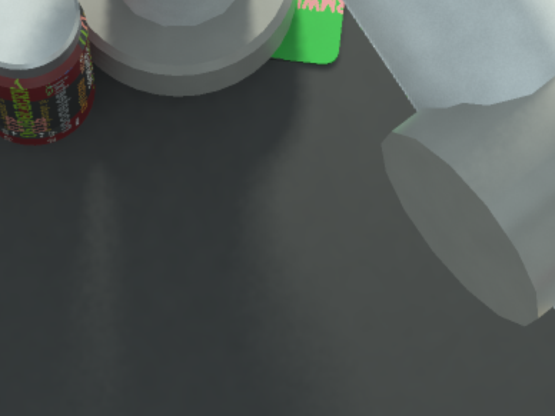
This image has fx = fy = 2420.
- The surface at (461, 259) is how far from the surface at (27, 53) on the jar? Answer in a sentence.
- That's roughly 12 in.
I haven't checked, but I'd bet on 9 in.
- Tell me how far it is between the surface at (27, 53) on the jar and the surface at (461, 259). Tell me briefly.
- 12 in
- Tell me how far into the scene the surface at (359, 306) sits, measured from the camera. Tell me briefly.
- Close to 50 in.
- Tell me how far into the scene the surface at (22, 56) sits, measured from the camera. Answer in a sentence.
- I'd estimate 48 in.
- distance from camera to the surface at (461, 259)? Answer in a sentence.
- Its depth is about 39 in.
